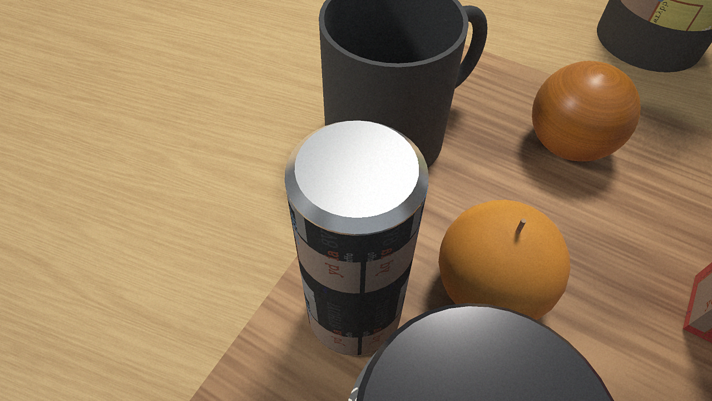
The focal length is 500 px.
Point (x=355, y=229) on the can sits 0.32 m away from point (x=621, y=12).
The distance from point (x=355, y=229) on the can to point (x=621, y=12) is 0.32 m.
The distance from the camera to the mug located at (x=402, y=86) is 0.247 m.
